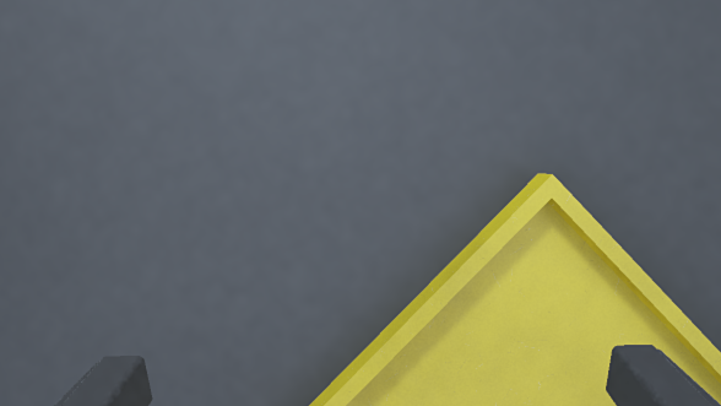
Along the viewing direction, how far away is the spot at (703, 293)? 16.8 centimeters
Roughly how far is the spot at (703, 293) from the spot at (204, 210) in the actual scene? 18.3 centimeters
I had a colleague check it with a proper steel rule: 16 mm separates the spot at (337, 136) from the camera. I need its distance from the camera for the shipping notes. That 16 mm doesn't fit this picture. I'd estimate 15.5 centimeters.
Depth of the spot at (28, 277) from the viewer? 15.4 centimeters
